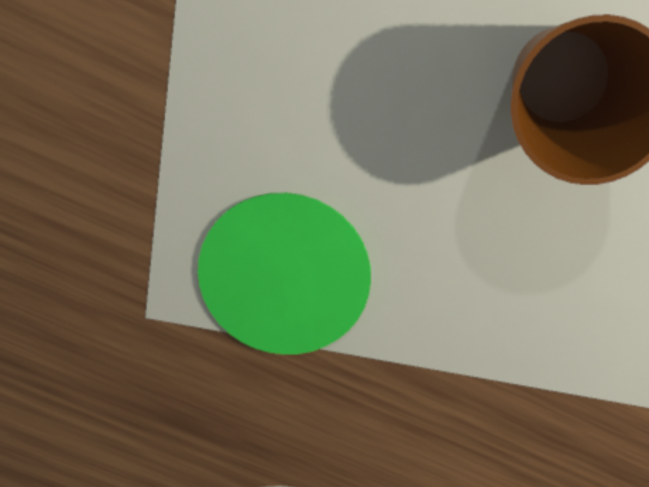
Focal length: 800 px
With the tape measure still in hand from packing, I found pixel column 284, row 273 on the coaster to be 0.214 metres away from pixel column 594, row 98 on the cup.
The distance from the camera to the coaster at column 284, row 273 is 0.504 metres.
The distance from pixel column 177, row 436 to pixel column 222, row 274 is 0.13 metres.
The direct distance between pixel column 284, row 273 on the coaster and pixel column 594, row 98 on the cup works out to 0.214 metres.
